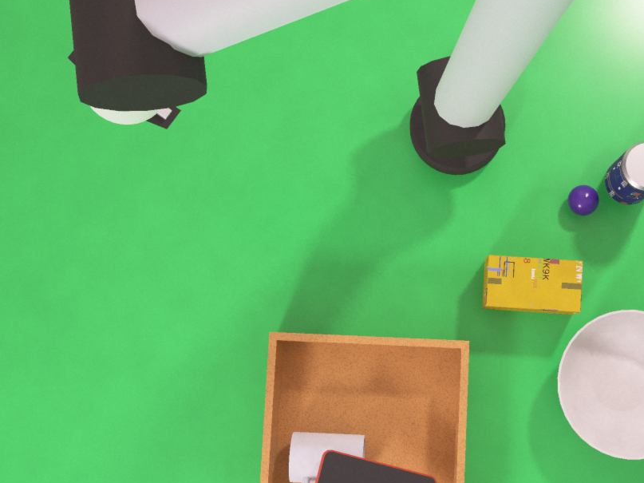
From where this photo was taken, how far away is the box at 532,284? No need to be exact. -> Roughly 130 cm.
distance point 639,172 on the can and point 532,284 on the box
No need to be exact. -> 20 cm or so.
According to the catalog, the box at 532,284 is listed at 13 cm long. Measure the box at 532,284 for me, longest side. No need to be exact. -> That's given as 13 cm.
